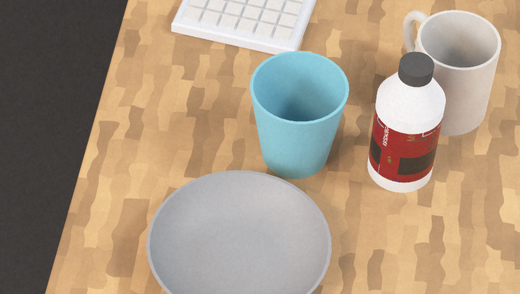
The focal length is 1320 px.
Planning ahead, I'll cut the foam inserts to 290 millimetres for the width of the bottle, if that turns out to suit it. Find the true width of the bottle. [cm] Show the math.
Distance from the camera: about 116.6 cm
Opposite edges: (374, 115), (440, 128)
Span in the image = sqrt((440 - 374)^2 + (128 - 115)^2) = 67 px
Actual span = distance from the camera * span in the image / focal length = 116.6 * 67 / 1320 = 5.9 cm
